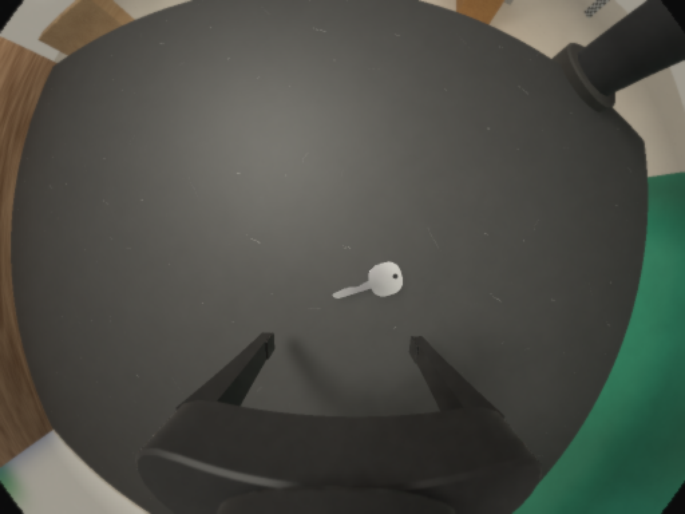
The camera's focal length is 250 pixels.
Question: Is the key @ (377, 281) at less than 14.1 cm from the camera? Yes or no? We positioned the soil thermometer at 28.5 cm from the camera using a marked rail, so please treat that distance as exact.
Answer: no

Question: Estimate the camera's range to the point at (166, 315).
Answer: 19.2 cm

